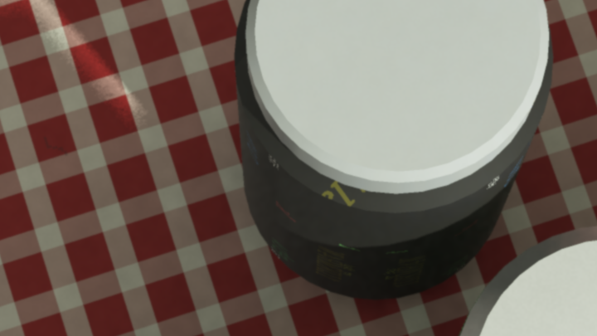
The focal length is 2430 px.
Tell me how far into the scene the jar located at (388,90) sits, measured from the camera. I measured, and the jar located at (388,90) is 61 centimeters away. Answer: Seen from the camera, the jar located at (388,90) lies at a depth of 61 centimeters.
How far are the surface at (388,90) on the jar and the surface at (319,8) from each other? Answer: As the crow flies, the surface at (388,90) on the jar to the surface at (319,8) is 2.7 centimeters.
